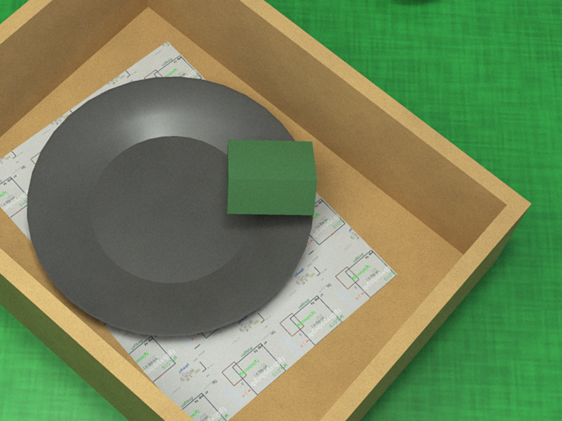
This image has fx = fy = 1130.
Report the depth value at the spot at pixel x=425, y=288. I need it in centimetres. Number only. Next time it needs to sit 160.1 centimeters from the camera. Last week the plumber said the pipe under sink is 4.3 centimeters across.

93.8

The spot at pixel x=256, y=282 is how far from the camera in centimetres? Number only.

91.5

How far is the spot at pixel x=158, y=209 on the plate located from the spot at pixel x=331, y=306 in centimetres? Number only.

16.5

